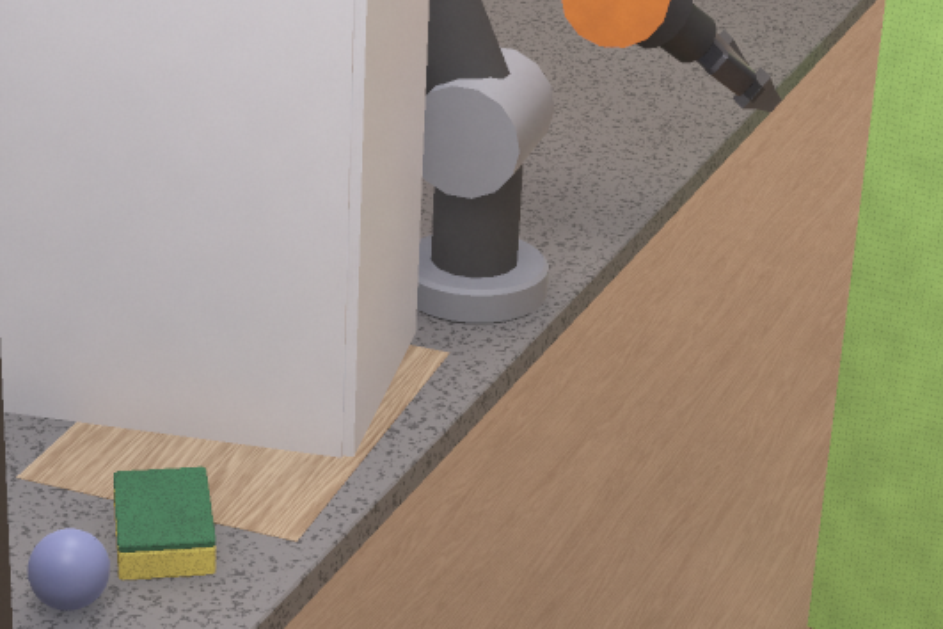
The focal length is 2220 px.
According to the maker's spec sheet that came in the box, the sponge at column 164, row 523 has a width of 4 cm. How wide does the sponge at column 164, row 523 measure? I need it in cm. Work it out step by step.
Actual span ≈ 4.0 cm, as given
Answer: 4.0 cm
